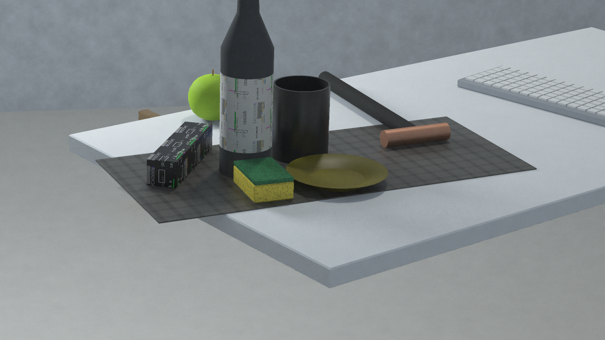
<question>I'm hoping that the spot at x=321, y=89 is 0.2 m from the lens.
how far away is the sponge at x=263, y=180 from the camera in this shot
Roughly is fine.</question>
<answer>~2.2 m</answer>
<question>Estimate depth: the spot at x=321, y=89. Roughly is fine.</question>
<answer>~2.4 m</answer>
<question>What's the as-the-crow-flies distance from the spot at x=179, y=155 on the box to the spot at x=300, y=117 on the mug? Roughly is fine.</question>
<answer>~0.2 m</answer>
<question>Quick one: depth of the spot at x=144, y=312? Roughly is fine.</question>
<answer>~3.7 m</answer>
